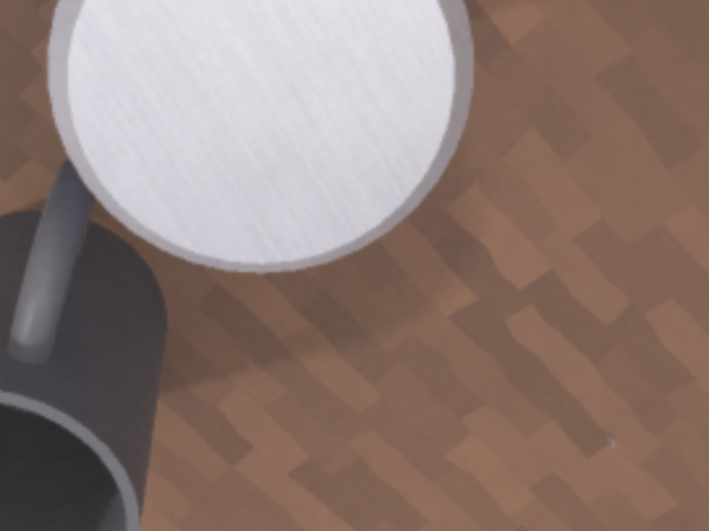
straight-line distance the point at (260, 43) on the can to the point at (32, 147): 5.5 in
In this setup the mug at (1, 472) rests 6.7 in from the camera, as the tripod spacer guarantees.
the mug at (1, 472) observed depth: 6.7 in
